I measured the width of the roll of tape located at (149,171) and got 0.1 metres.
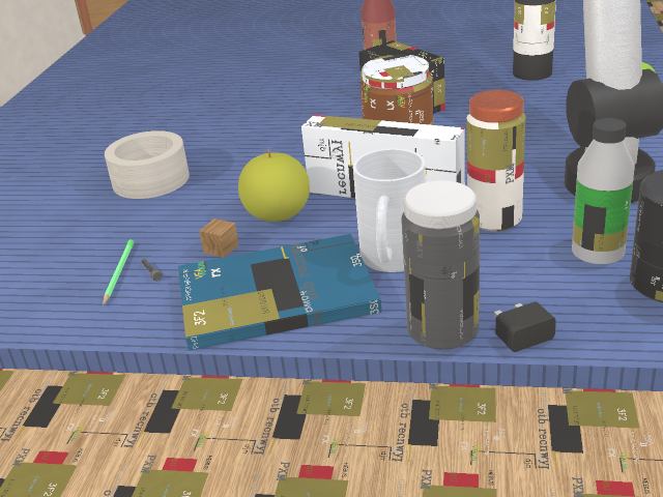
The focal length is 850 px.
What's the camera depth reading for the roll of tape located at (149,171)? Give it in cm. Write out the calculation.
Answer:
Real size = 10.0 cm, as given
Opposite edges: (109, 174), (184, 155)
Apparent size = √((184 − 109)² + (174 − 155)²) = 77 px
Depth = focal length × real size / apparent size = 850 × 10.0 / 77 = 110.4 cm
